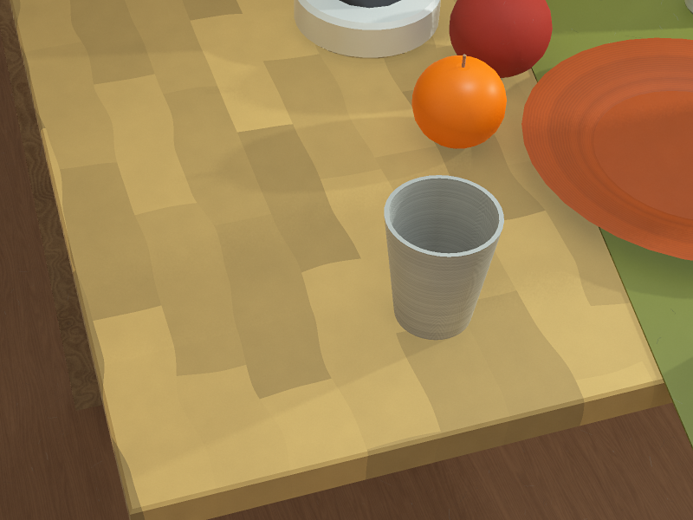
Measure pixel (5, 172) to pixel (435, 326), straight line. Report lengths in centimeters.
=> 166 cm
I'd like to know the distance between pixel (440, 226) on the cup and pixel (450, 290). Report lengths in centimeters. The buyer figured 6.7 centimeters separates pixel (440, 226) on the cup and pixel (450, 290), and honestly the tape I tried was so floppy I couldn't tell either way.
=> 6.1 cm
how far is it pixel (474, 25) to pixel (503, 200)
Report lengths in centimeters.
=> 15 cm
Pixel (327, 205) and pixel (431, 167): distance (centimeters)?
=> 9 cm
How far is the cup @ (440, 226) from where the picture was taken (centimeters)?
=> 81.2 cm
